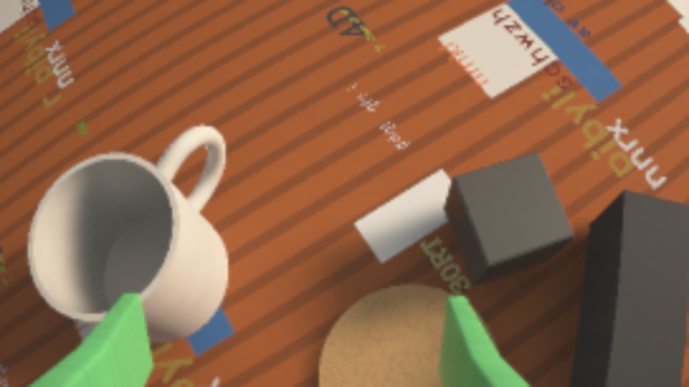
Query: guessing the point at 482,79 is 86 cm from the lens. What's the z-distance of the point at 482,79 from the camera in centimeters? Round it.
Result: In camera coordinates, the point at 482,79 has a depth of 33 cm.
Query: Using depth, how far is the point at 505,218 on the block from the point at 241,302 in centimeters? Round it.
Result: In the real scene, the point at 505,218 on the block and the point at 241,302 are separated by 14 cm, point to point.
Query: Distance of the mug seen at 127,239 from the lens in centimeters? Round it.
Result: The camera sees the mug seen at 127,239 at a depth of 30 cm.
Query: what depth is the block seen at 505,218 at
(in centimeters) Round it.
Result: The camera sees the block seen at 505,218 at a depth of 25 cm.
